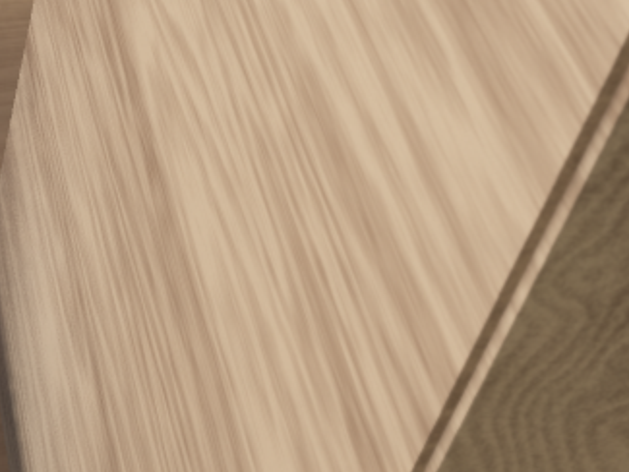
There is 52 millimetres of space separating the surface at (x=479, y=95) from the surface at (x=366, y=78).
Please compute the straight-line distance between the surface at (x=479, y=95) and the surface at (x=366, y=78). 52 millimetres
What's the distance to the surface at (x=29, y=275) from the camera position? 662 millimetres
